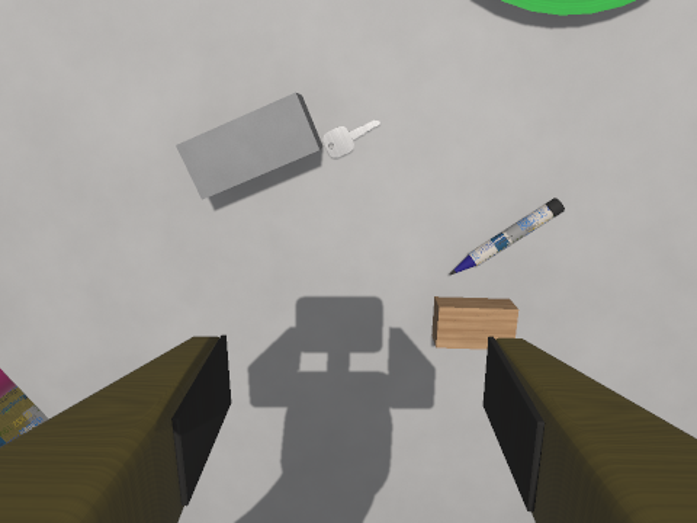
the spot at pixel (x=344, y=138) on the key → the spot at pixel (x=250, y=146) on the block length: 6.8cm.
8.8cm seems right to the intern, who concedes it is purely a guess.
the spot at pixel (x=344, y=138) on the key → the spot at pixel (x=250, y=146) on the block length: 6.8cm.
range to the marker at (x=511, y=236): 36.1cm.
